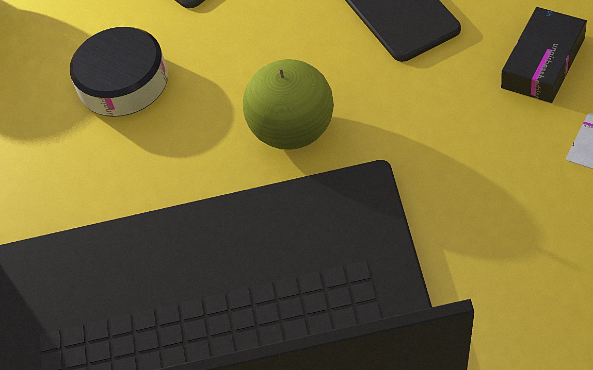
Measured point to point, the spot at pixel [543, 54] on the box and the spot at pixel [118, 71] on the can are 37.2 centimeters apart.
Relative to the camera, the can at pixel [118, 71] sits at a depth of 103.2 centimeters.
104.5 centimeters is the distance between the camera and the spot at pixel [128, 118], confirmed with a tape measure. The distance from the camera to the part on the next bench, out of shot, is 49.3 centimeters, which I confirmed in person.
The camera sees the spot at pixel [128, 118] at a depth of 104.5 centimeters.
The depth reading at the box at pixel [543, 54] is 99.3 centimeters.
